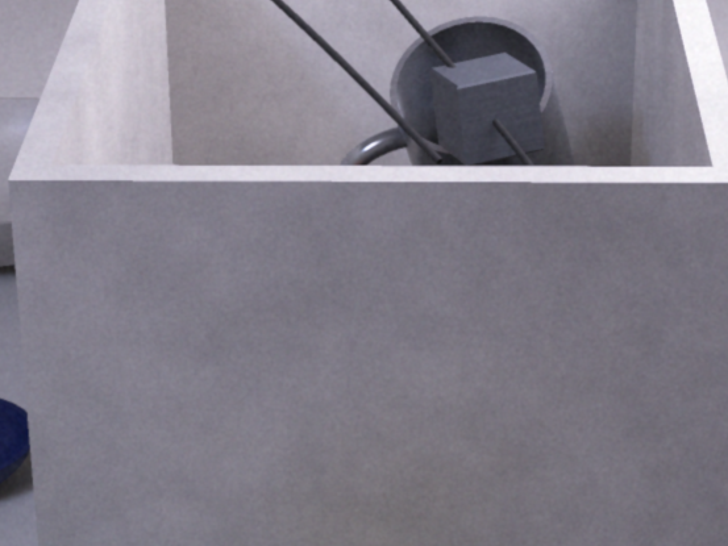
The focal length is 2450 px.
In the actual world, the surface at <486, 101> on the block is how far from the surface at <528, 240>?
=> 0.176 meters
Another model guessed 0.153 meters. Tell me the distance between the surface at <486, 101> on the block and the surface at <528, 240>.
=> 0.176 meters
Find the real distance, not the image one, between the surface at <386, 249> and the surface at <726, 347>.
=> 0.128 meters
